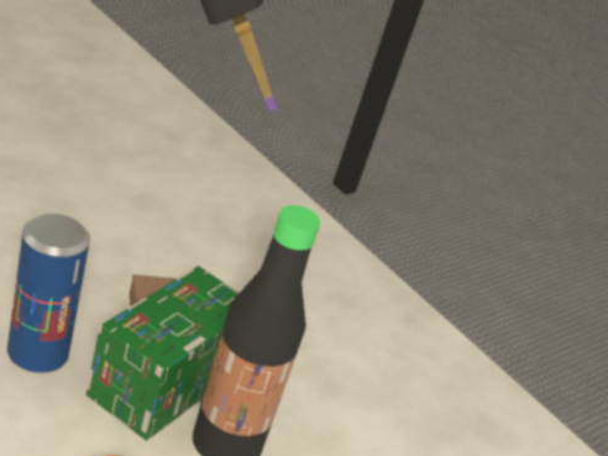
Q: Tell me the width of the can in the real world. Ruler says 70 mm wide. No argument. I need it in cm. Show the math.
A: Real size = 7.0 cm (given)
No estimate is needed, so the answer is 7.0 cm.
